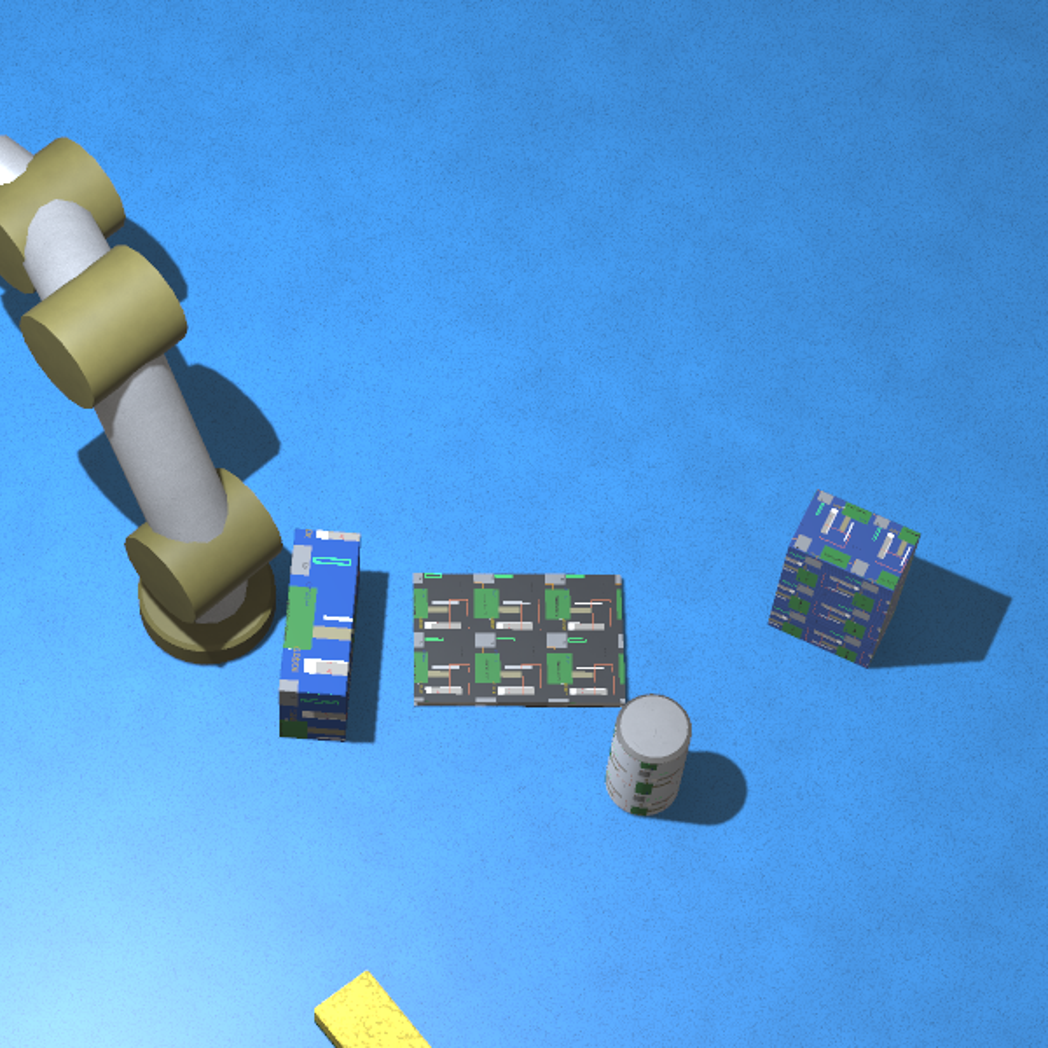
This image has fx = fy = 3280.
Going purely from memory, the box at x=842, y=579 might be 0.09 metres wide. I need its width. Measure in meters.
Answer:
Around 0.1 metres.
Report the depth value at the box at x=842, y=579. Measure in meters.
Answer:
Around 2.87 metres.
